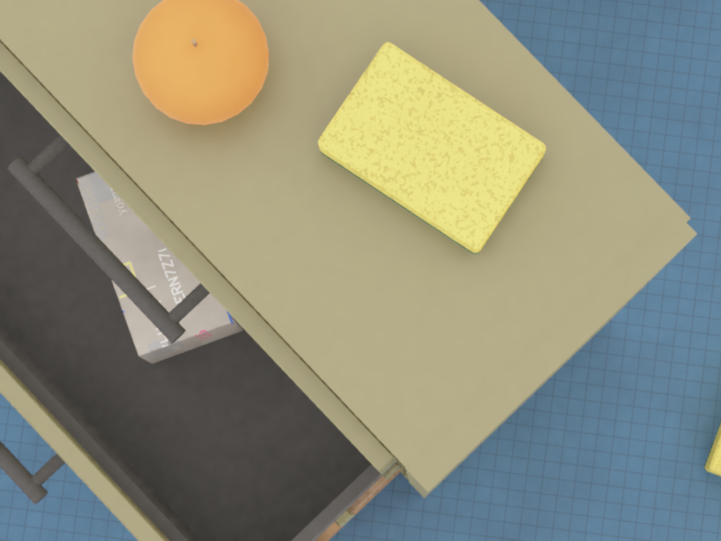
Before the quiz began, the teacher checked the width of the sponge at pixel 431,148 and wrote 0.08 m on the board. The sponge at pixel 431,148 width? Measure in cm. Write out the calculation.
True size ≈ 8.0 cm (your figure)
So the width is 8.0 cm.
